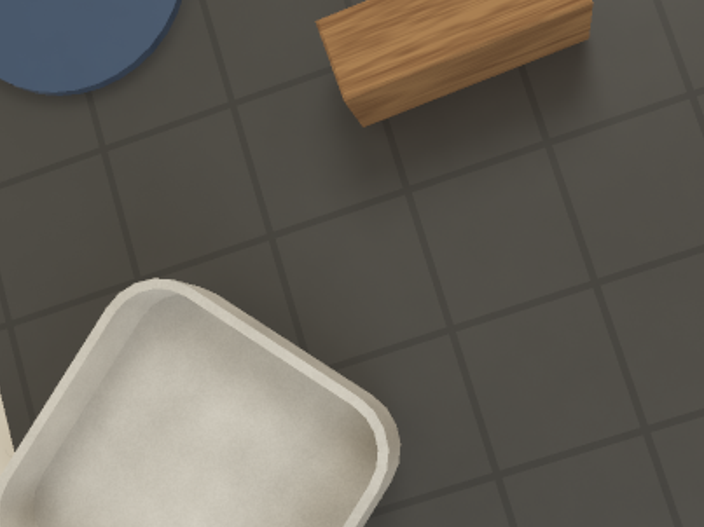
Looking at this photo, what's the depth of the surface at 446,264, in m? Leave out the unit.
0.303
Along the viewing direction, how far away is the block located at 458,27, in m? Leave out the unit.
0.28
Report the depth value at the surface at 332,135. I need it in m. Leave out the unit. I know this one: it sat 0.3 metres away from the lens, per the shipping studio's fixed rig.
0.3
